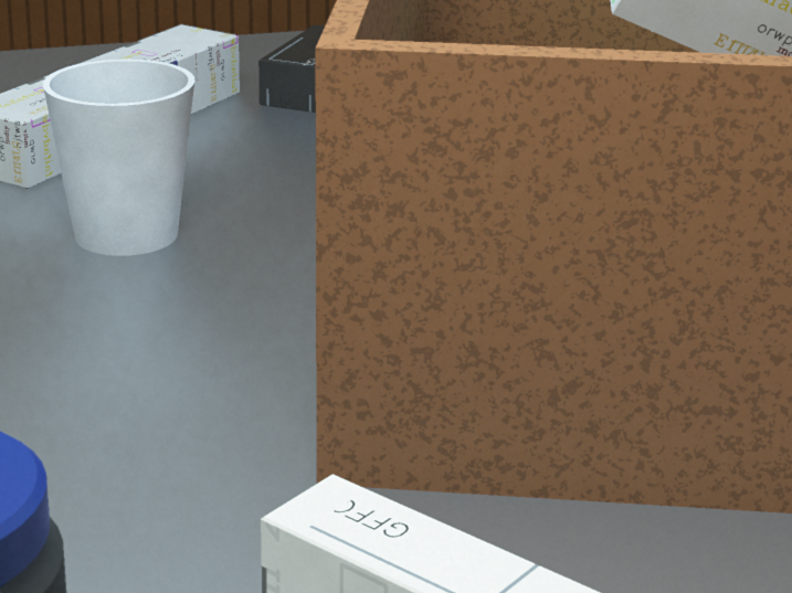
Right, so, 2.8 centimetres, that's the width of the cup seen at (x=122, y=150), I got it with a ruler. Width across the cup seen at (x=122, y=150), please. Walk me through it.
Actual span ≈ 2.8 cm, as given
There's nothing to calculate: the width is 2.8 cm.
